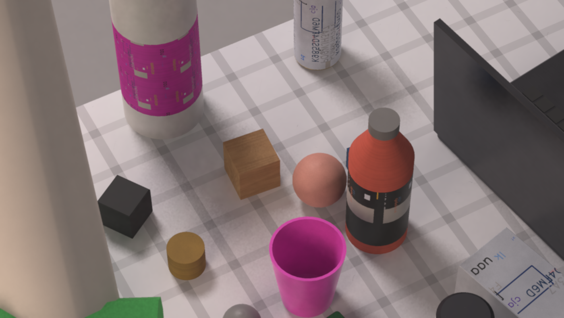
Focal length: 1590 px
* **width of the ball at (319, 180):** 0.06 metres
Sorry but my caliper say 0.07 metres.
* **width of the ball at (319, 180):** 0.07 metres
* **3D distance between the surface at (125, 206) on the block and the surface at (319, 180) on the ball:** 0.25 metres
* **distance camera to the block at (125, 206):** 2.05 metres
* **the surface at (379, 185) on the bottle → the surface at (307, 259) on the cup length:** 0.15 metres
